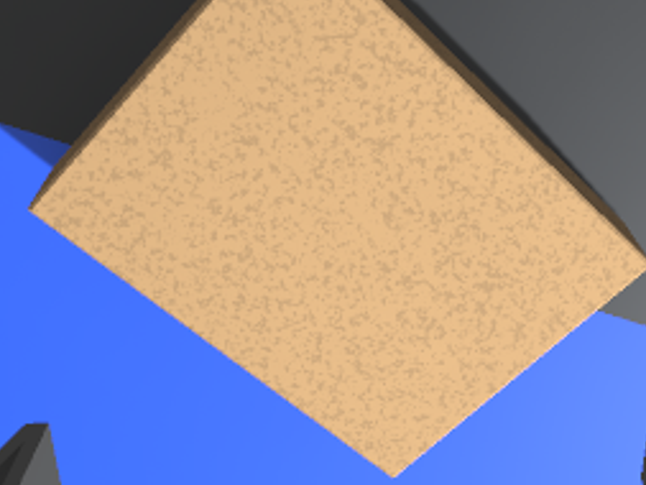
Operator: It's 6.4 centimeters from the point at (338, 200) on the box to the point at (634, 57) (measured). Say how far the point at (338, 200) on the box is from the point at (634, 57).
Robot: 6.4 centimeters
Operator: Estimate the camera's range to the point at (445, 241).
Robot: approx. 17.7 centimeters
